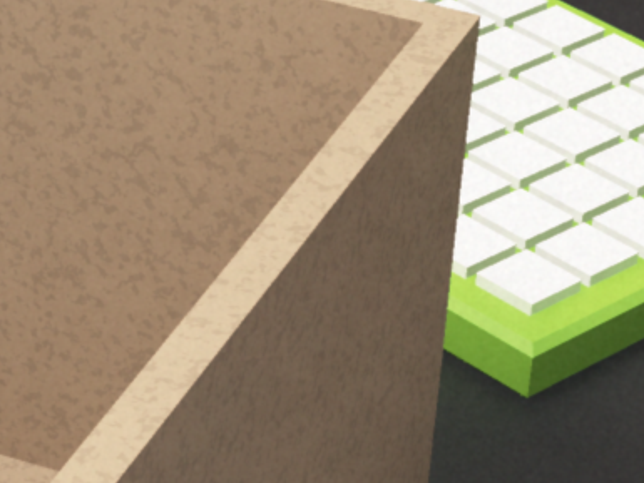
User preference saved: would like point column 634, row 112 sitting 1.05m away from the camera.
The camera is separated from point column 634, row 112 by 0.78m.
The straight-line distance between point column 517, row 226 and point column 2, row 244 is 0.14m.
